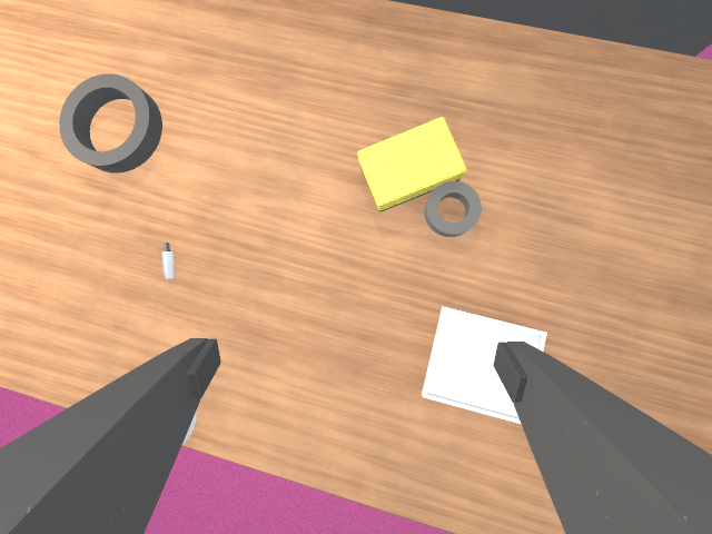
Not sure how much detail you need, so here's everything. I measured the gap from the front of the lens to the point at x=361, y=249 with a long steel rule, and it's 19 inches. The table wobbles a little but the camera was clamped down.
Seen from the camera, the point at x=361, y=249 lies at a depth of 19 inches.
